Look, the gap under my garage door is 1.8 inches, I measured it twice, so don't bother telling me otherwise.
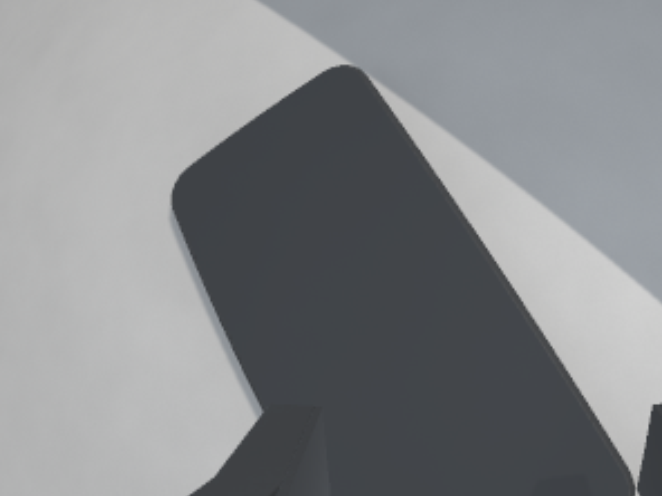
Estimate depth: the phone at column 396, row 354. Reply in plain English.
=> The scene depth at the phone at column 396, row 354 is 5.6 inches.
